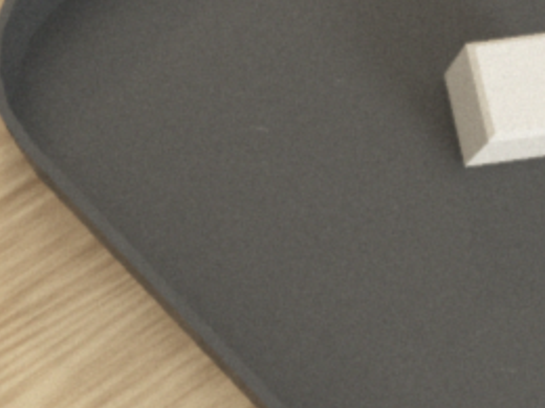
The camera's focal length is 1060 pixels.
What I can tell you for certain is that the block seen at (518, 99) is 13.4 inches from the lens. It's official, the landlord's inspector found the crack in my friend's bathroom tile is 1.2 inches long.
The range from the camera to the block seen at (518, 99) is 13.4 inches.
